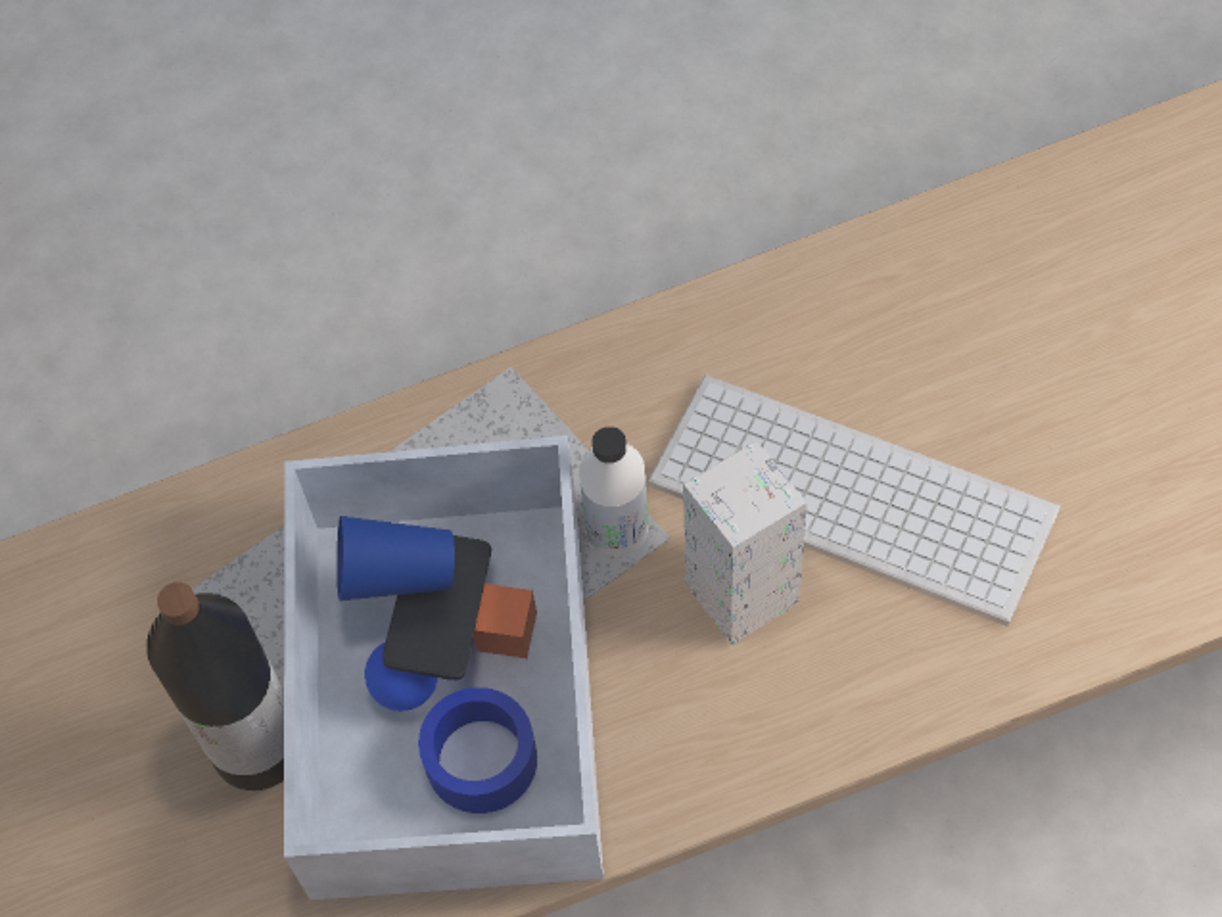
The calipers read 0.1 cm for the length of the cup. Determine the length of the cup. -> Roughly 0.1 m. The 0.1 cm figure must have the wrong number or unit.
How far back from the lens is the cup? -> approx. 1.76 m
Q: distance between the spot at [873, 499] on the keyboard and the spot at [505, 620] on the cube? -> approx. 0.37 m
